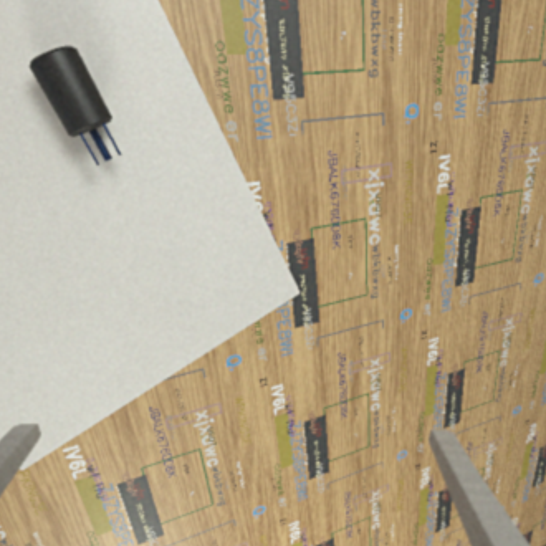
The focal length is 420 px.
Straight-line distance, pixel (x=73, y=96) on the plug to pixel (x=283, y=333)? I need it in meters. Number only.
0.196

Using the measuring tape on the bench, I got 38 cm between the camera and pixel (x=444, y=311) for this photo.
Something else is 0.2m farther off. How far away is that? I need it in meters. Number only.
0.58

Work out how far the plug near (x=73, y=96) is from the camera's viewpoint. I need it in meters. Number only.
0.224

